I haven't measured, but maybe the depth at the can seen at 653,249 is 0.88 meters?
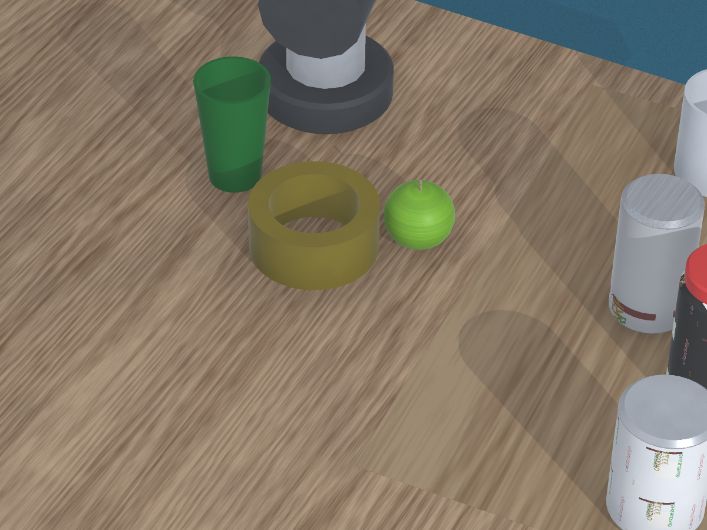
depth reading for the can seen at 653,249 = 1.78 meters
